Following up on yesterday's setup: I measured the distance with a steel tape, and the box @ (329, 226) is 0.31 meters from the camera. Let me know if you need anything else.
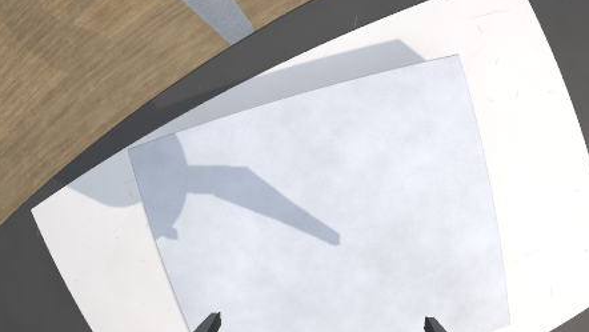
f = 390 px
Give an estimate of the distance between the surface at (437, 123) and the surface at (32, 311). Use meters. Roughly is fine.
Approx. 0.54 meters.
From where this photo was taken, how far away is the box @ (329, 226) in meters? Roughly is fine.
0.31 meters.
